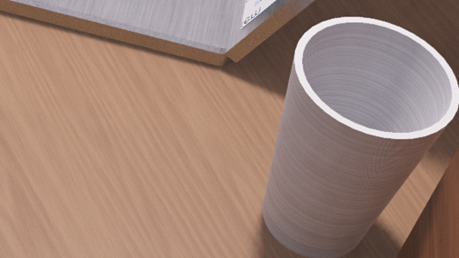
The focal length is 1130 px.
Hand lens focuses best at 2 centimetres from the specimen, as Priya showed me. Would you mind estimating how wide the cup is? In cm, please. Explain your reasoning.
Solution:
Depth ≈ 45.3 cm
Edge pixels: (286, 93), (404, 181)
Size in the image = √((404 − 286)² + (181 − 93)²) = 147 px
Actual size = depth × size in the image ÷ focal length = 45.3 × 147 ÷ 1130 = 5.9 cm
